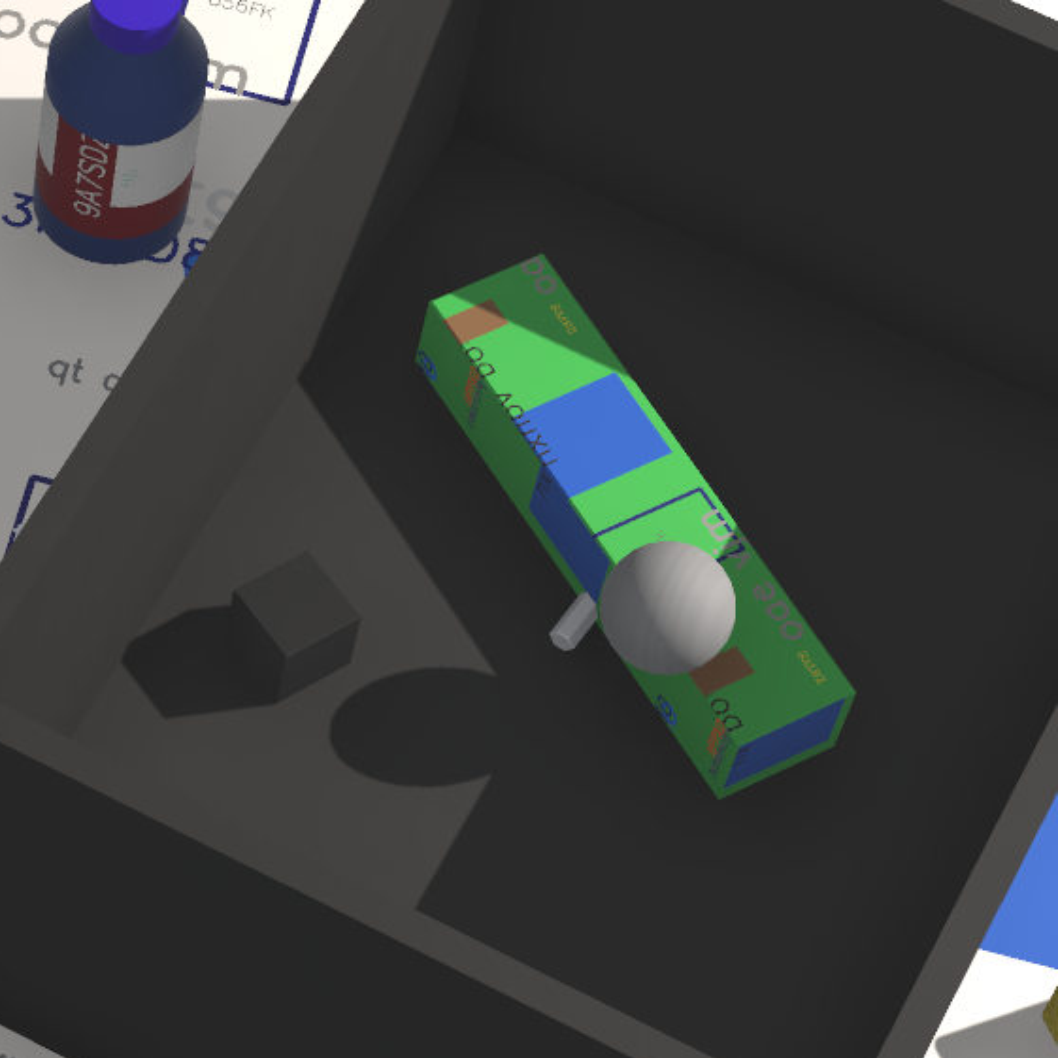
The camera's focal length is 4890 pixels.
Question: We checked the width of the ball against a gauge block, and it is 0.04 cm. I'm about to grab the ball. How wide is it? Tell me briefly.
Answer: I think there's been a mix-up: it looks like 0.04 m, not 0.04 cm.

